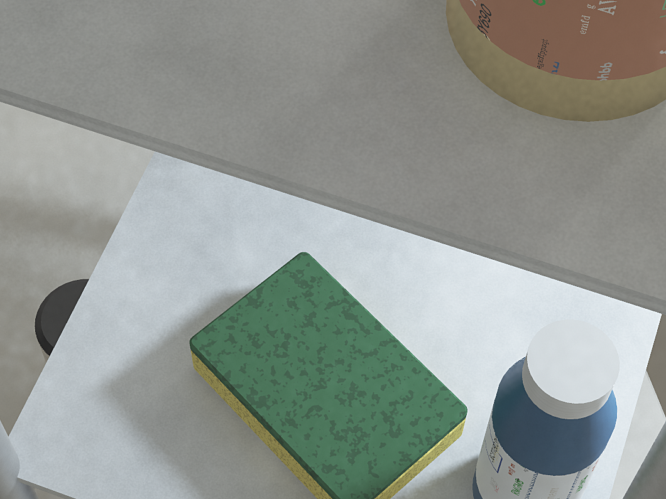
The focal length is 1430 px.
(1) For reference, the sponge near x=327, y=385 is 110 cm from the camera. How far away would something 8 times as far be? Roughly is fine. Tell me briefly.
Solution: Going by the figure you gave, it's 880 cm.
